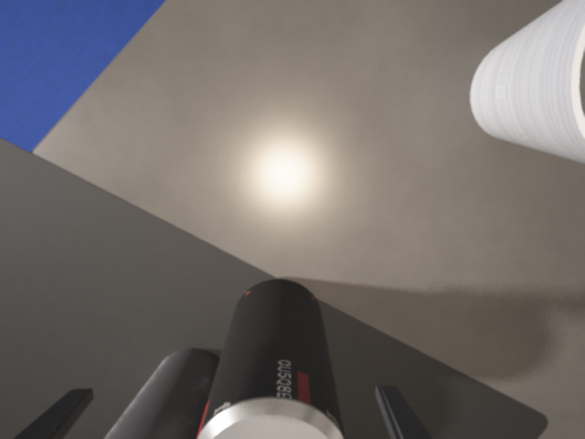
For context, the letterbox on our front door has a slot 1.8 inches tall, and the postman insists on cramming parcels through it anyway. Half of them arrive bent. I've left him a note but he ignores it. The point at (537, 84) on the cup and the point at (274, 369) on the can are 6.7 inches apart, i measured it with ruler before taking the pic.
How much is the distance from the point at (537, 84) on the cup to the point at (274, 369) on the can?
I get 6.7 inches.
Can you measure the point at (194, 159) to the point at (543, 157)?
9.4 inches
